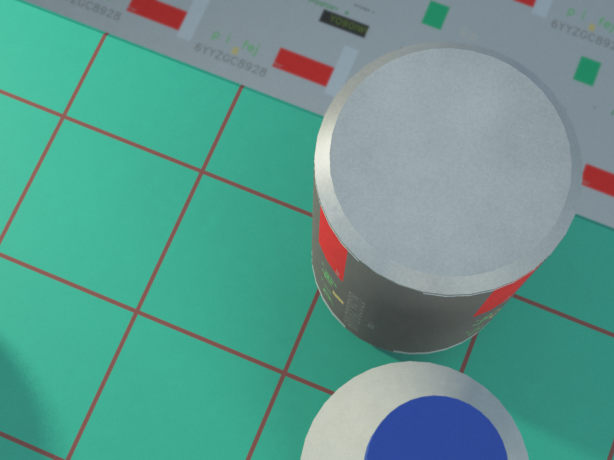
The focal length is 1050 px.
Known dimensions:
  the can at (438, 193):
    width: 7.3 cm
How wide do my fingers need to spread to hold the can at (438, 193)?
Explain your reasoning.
True span ~ 7.3 cm (given)
No estimate is needed, so the answer is 7.3 cm.
